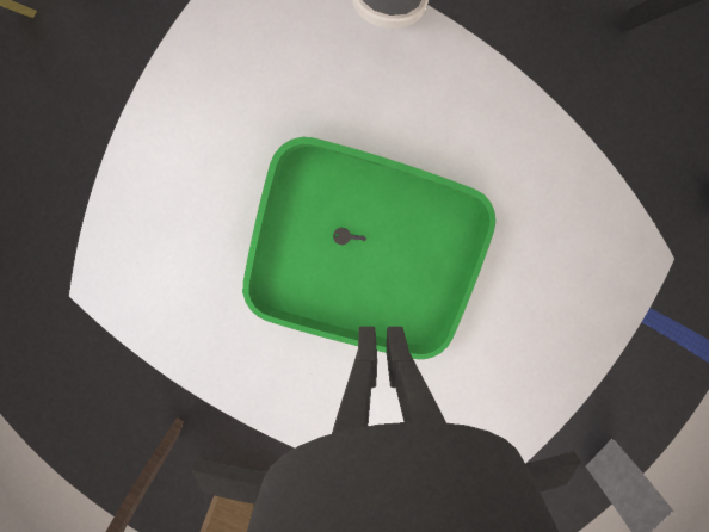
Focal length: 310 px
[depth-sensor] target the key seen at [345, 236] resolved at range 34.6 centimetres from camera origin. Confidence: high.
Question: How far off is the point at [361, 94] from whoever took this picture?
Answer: About 31.1 centimetres.

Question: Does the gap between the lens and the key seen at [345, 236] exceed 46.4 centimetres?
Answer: Nope.

